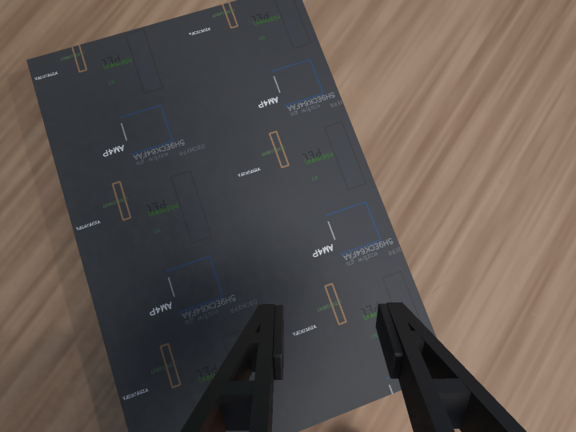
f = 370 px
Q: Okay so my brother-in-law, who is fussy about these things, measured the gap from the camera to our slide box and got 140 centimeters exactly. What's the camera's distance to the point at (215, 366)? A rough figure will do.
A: 18 centimeters
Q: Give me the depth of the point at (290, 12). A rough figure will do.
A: 21 centimeters
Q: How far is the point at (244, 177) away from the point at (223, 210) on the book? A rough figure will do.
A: 2 centimeters
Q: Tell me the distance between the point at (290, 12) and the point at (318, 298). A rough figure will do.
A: 16 centimeters
